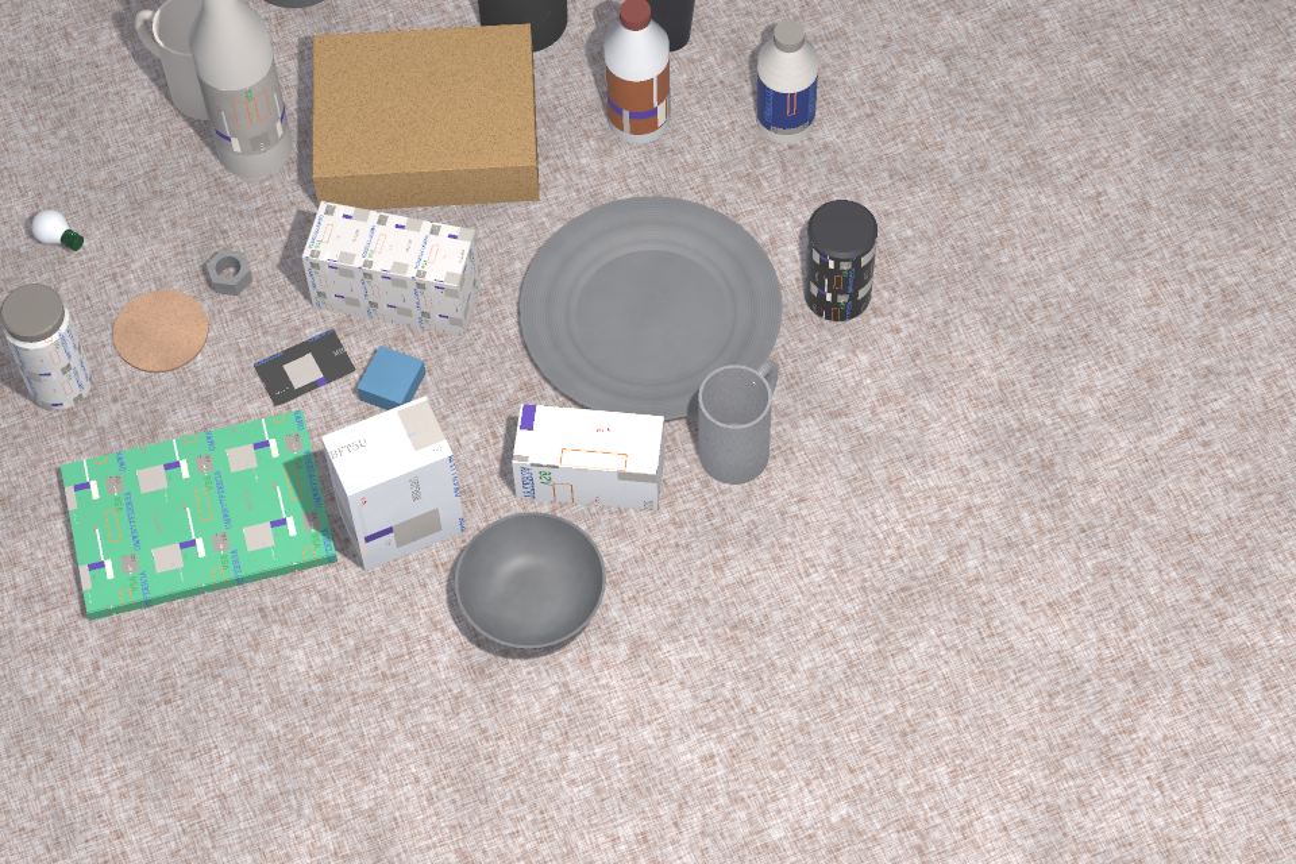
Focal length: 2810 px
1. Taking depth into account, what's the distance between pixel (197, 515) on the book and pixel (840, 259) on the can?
Roughly 65 centimetres.
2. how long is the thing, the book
Roughly 23 centimetres.
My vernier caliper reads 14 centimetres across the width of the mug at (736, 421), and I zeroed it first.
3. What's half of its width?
7 centimetres.
